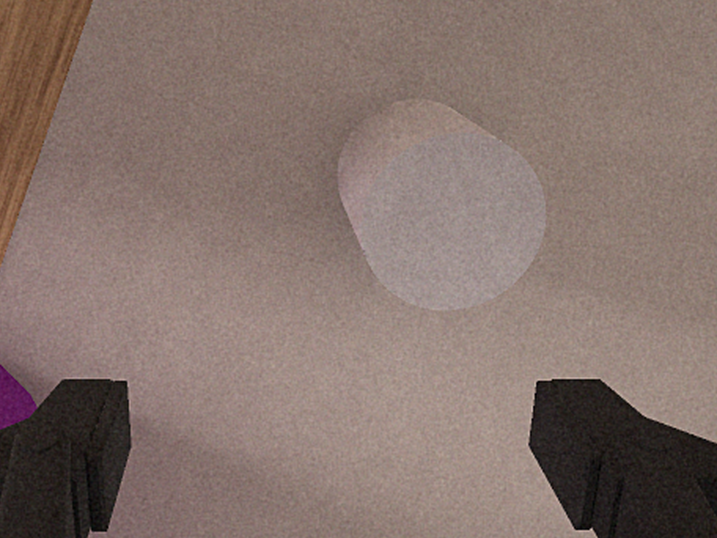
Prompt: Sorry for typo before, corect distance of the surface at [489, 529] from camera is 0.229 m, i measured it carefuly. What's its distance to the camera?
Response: The stated value is 0.229 m.

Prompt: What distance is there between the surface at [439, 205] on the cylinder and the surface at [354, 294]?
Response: It comes to 0.054 m.

